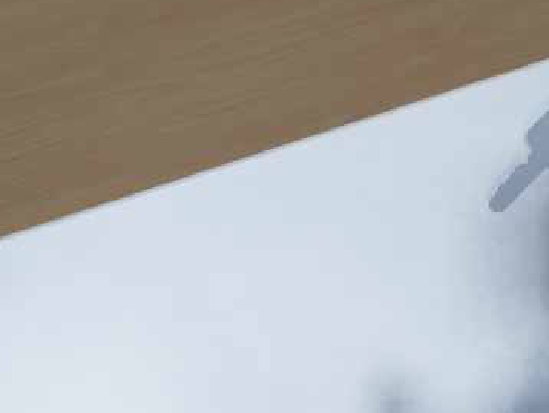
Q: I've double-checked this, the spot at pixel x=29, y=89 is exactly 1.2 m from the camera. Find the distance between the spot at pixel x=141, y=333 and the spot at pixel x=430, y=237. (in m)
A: approximately 0.112 m
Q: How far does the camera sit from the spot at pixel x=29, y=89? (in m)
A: 1.2 m
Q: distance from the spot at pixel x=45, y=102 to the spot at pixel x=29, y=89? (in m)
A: approximately 0.028 m
